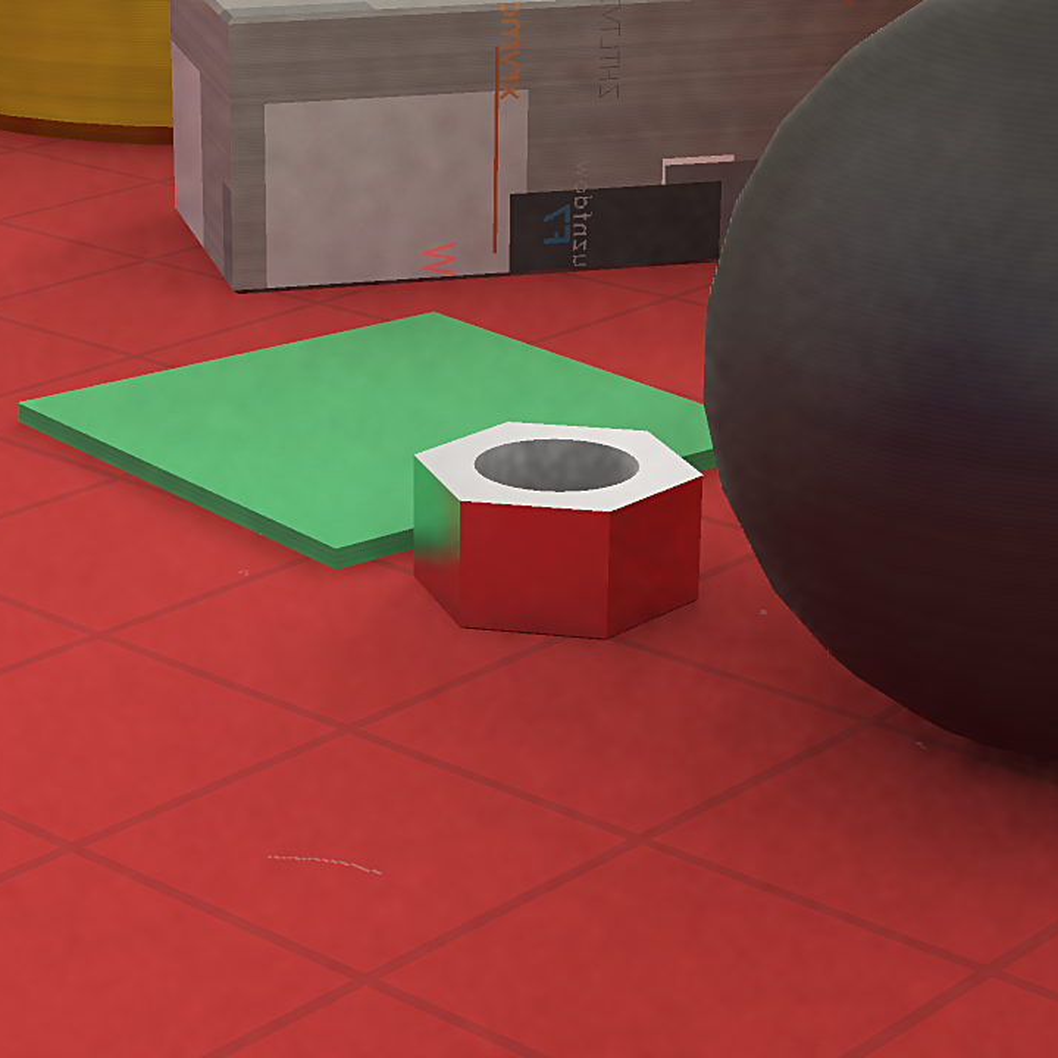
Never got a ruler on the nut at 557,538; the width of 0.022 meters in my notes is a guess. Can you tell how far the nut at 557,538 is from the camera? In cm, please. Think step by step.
Physical size ≈ 2.9 cm
Endpoints: (415, 521), (699, 540)
Apparent size = √((699 - 415)² + (540 - 521)²) = 285 px
Focal length ≈ 3060 px
Distance = focal length · physical size / apparent size = 3060 · 2.9 / 285 = 31.1 cm
